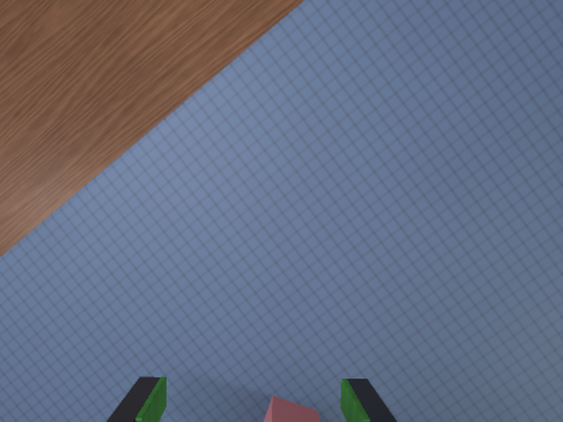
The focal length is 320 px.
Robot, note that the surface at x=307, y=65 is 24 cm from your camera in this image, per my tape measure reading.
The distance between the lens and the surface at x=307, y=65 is 24 cm.
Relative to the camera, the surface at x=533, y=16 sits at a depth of 24.4 cm.
